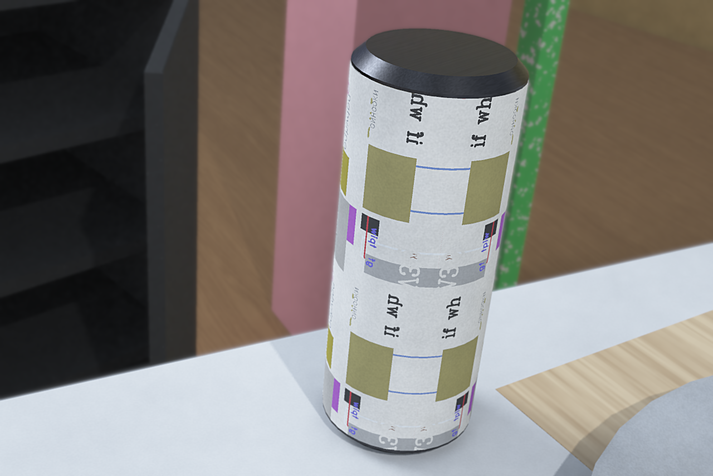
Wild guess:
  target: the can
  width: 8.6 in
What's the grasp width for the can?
2 in
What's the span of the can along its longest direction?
5.5 in
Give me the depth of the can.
11.4 in
